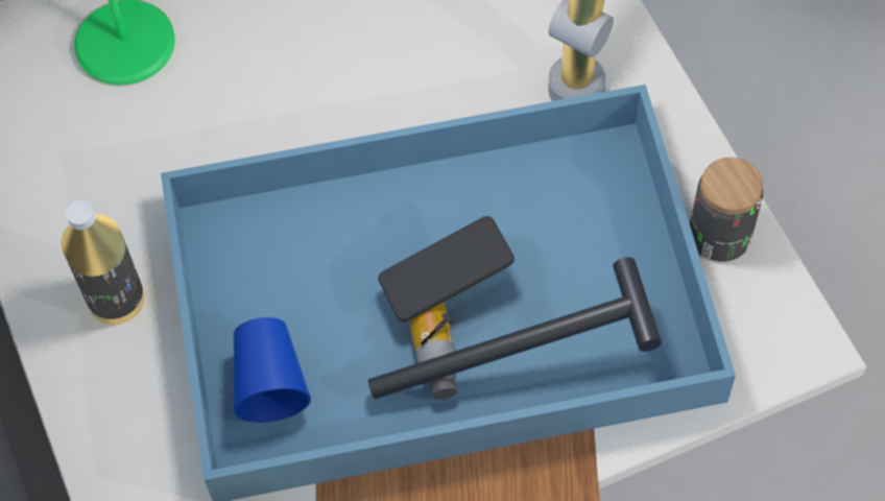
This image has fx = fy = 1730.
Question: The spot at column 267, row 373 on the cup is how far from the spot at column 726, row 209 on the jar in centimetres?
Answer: 55 centimeters

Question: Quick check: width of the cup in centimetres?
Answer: 8 centimeters

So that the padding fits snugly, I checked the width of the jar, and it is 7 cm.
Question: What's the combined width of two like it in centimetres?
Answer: 14 centimeters

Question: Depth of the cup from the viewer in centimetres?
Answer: 183 centimeters

